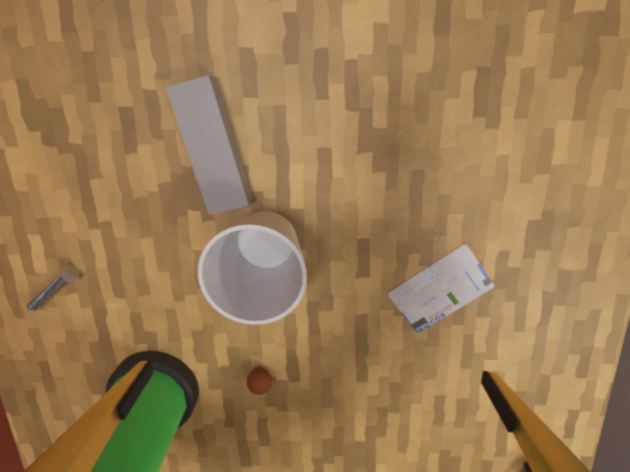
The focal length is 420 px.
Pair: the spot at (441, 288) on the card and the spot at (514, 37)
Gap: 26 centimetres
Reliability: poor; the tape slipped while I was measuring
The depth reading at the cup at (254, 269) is 38.3 centimetres.
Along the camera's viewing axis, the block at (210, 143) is 33.5 centimetres out.
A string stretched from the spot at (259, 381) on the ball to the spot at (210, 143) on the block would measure 23 centimetres.
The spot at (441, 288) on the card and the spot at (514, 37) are 22 centimetres apart.
